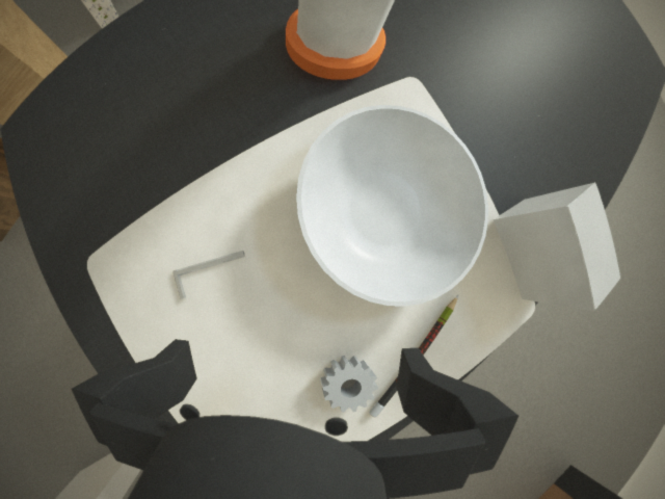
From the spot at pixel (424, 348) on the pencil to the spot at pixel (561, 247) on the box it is 137 millimetres.
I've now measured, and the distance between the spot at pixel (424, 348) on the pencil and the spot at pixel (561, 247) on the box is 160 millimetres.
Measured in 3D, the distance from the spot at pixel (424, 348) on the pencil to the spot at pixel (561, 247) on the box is 160 millimetres.
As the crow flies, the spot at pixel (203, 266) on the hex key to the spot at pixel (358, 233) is 142 millimetres.
